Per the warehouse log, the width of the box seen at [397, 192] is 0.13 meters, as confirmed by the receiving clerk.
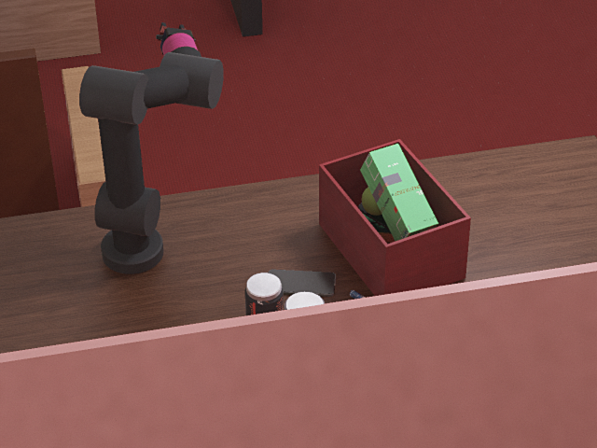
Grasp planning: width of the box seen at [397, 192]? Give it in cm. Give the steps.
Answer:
Physical size ≈ 13.0 cm (as stated)
There's nothing to calculate: the width is 13.0 cm.
